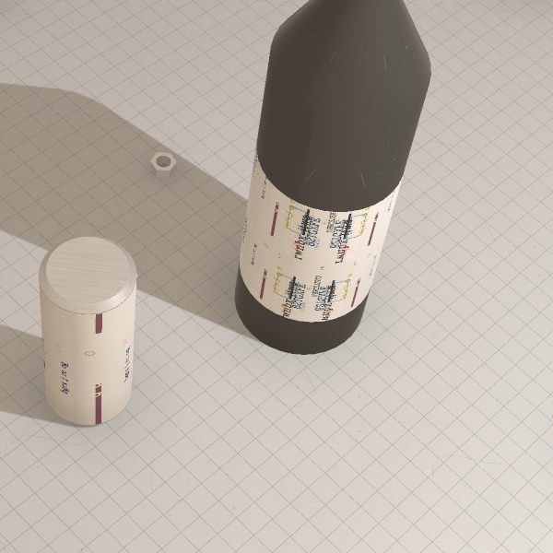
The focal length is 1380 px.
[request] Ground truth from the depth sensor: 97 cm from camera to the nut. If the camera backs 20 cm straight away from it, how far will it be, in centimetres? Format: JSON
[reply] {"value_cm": 117}
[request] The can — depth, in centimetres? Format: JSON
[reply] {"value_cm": 76}
